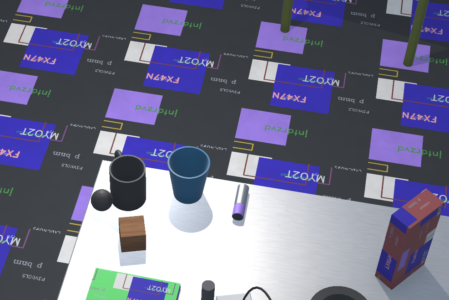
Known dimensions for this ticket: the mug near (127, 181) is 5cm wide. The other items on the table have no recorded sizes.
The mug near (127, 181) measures 5cm across.
